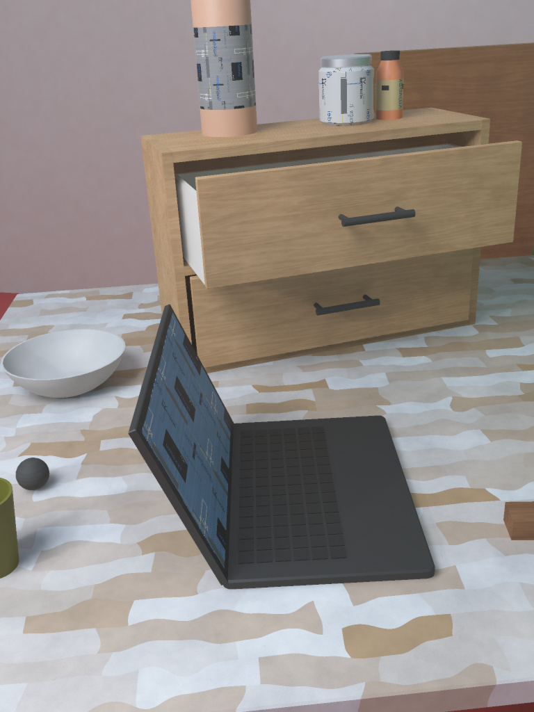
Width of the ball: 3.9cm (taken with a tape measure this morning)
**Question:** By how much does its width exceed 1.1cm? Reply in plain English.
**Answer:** Going by the figure you gave, it's 2.8cm.

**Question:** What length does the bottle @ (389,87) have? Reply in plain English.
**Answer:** 10.4cm end to end.

